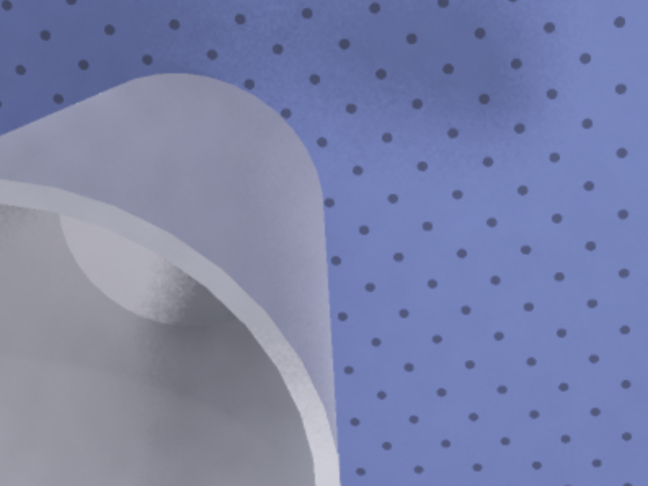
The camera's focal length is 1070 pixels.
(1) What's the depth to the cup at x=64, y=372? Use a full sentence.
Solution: The depth of the cup at x=64, y=372 is 20.4 cm.
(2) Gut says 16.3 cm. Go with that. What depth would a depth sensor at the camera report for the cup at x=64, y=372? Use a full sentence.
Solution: The distance from the camera to the cup at x=64, y=372 is 20.4 cm.
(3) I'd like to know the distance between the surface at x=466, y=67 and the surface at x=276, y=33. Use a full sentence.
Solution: The straight-line distance between the surface at x=466, y=67 and the surface at x=276, y=33 is 3.7 cm.
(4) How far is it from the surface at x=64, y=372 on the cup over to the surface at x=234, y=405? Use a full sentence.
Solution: The distance from the surface at x=64, y=372 on the cup to the surface at x=234, y=405 is 3.3 cm.
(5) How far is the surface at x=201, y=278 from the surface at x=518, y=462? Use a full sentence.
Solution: Between the surface at x=201, y=278 and the surface at x=518, y=462, the distance is 13.3 cm.
